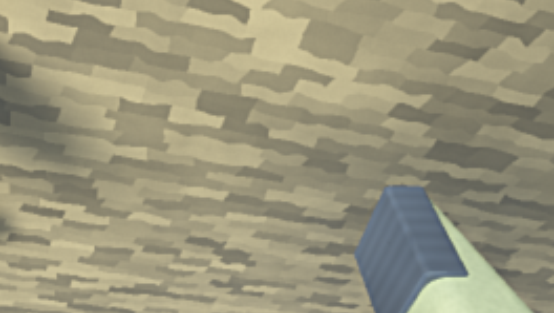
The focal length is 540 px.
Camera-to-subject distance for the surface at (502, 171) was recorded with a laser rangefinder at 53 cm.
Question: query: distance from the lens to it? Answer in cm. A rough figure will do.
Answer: From what you told me, 53 cm.

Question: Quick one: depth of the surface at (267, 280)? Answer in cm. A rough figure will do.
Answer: 61 cm.

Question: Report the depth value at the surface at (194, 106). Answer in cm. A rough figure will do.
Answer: It's 39 cm away.

